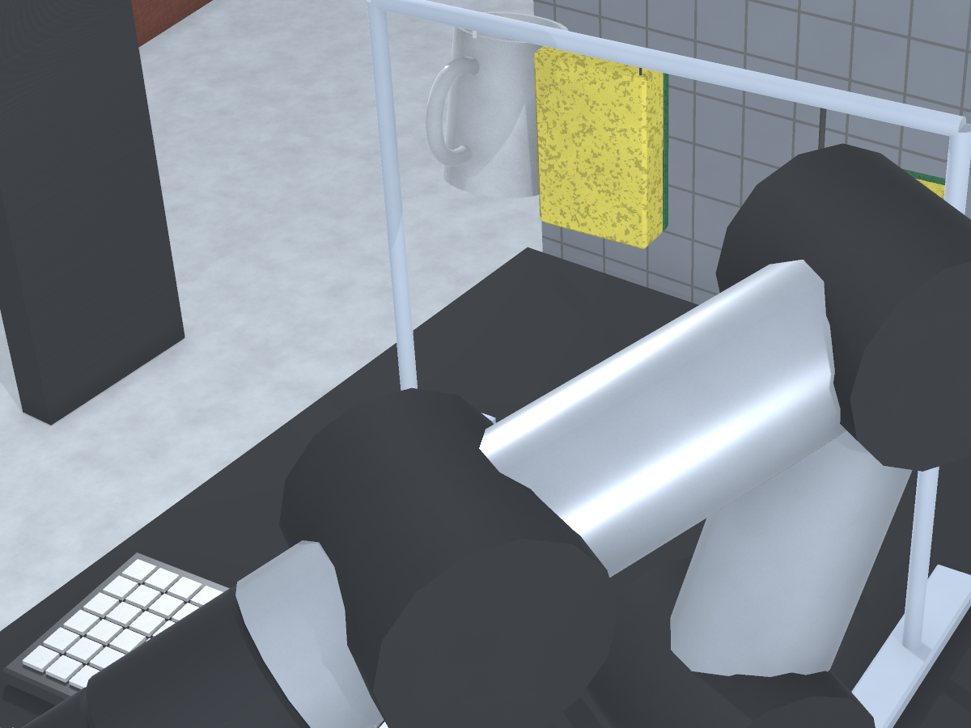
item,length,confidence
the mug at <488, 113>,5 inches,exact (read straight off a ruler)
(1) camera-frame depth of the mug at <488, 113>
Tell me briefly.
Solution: Depth: 59 inches.
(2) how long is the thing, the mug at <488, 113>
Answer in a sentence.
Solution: It's 5 inches long.
